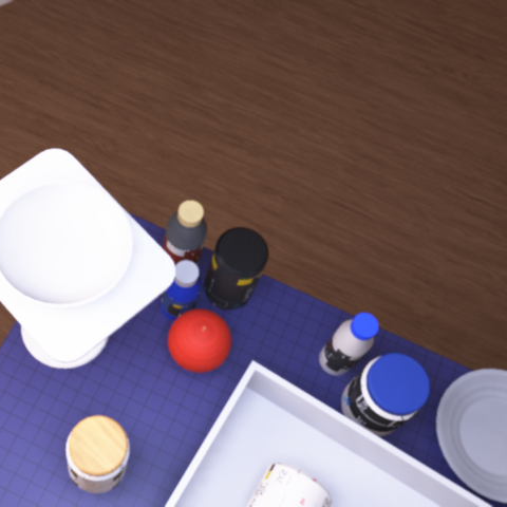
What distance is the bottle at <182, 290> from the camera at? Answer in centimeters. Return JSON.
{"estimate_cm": 101.4}
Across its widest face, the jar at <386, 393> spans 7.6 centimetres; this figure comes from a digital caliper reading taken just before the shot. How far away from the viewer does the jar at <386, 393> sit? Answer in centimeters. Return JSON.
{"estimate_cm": 95.7}
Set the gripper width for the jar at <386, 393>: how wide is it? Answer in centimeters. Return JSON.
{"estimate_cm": 7.6}
